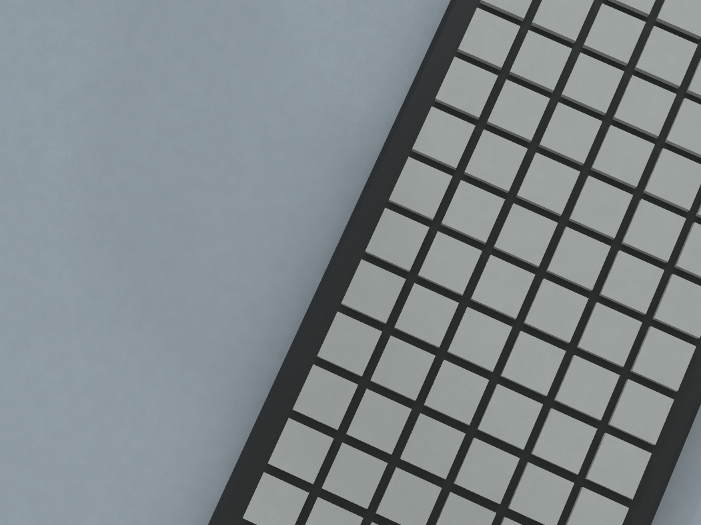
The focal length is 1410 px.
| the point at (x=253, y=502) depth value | 44.9 cm. |
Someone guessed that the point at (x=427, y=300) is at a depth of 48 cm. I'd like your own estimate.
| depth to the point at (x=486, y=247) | 46.7 cm. |
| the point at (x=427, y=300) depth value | 46.1 cm. |
